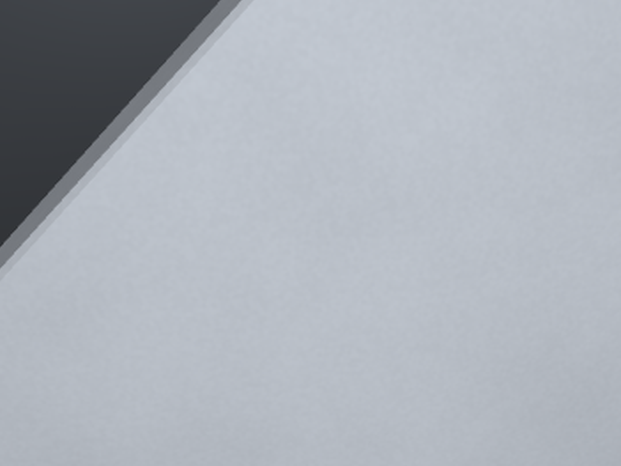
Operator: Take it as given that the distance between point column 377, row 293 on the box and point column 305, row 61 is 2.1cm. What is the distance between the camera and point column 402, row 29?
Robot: That's 6.4cm.
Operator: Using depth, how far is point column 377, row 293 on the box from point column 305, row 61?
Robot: From what you told me, 2.1cm.
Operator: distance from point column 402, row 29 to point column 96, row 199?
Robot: Straight line: 2.8cm.
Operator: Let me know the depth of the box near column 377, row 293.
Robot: The depth is 7.3cm.
